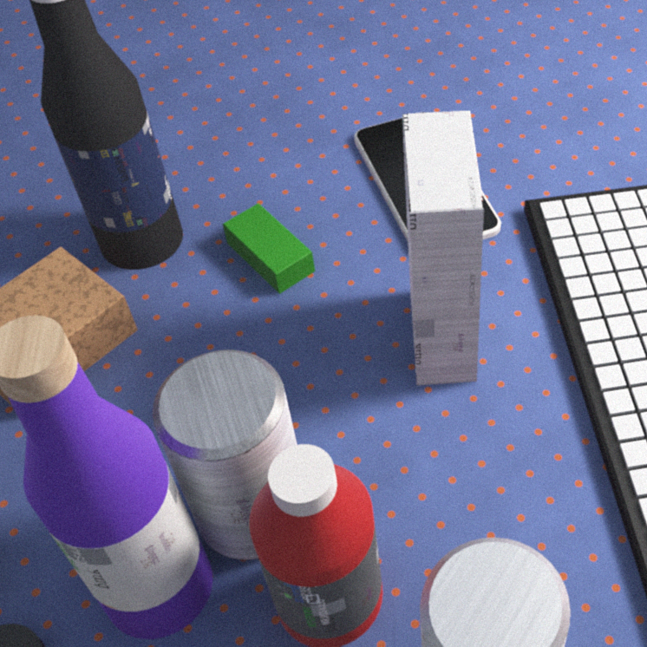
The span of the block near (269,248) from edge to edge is 4 cm.
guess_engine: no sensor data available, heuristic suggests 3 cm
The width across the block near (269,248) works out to 4 cm.
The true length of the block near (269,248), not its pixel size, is 7 cm.
